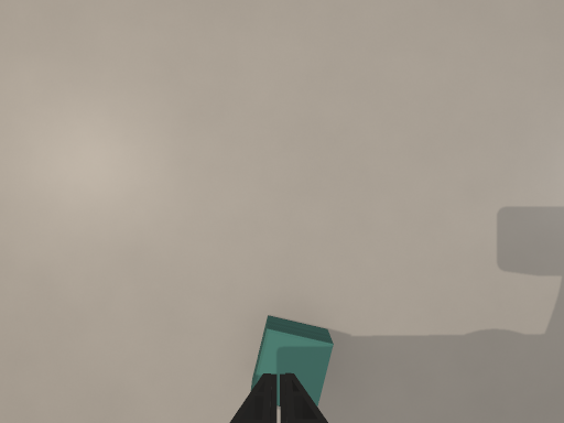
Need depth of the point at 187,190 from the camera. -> 18.1 centimetres
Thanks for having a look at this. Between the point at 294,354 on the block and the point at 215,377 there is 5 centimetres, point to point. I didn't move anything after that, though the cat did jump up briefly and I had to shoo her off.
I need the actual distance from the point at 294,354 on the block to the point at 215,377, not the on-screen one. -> 5 centimetres
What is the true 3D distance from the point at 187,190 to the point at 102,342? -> 9 centimetres
